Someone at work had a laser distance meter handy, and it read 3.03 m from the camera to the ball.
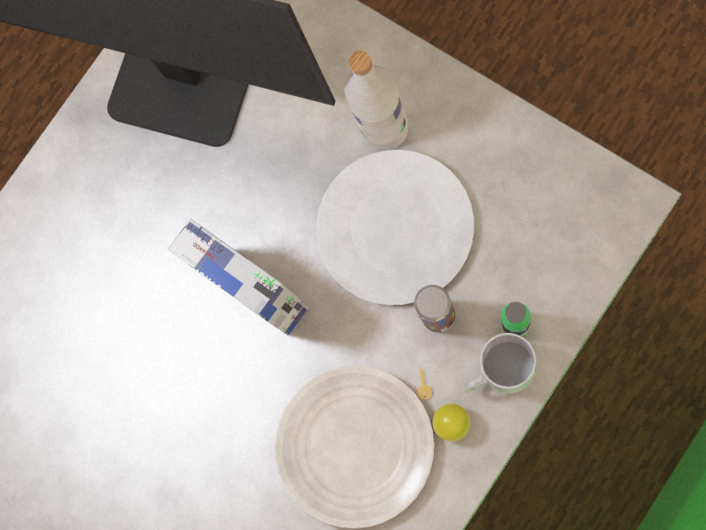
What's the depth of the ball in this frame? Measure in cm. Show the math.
Distance from the camera = 303.0 cm (your figure)
No estimate is needed, so the answer is 303.0 cm.
